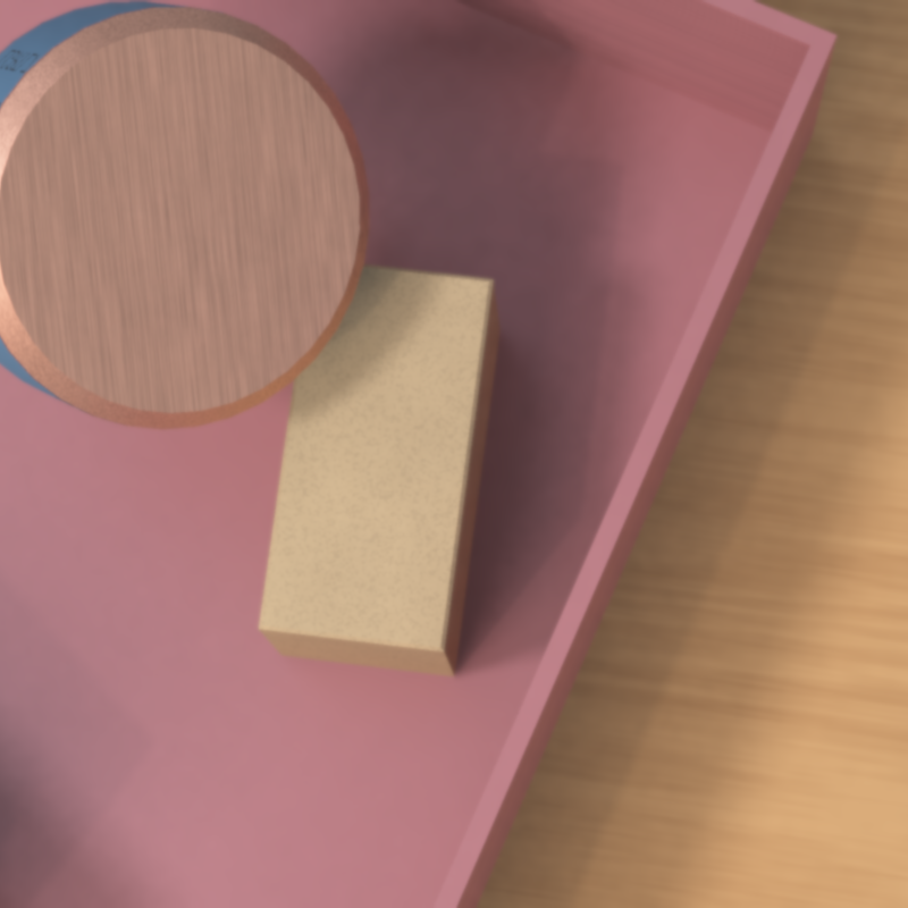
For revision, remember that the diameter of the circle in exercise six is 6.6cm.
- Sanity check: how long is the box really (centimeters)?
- 8.8cm
